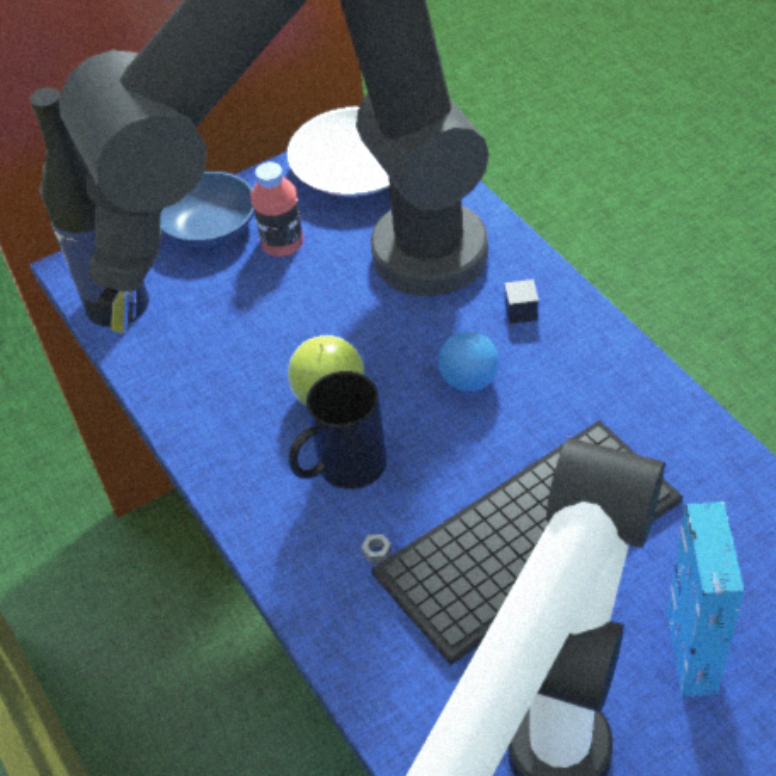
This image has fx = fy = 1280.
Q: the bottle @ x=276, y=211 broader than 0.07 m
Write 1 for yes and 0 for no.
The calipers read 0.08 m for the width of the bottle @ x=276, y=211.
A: 1
